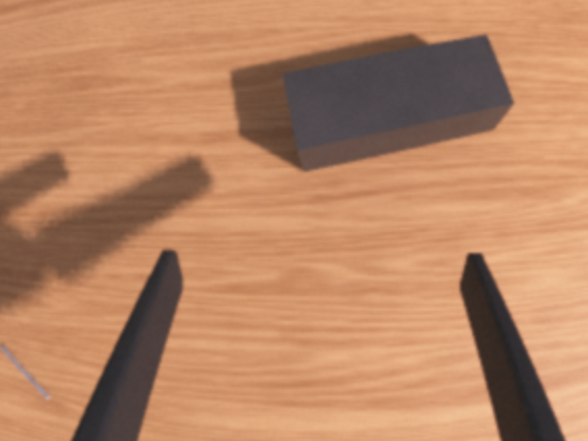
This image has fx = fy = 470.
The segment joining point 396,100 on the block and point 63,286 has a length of 20.5cm.
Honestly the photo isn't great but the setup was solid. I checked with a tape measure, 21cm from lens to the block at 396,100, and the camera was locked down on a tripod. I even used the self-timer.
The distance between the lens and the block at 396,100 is 21cm.
